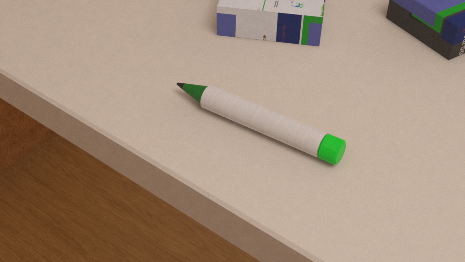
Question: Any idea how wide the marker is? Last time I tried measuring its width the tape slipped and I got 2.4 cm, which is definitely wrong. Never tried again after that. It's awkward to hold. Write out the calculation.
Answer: Distance ≈ 38.8 cm
Edge pixels: (255, 130), (265, 107)
Apparent span = √((265 - 255)² + (130 - 107)²) = 25 px
Focal length ≈ 660 px
Real span = distance × apparent span / focal length = 38.8 × 25 / 660 = 1.5 cm
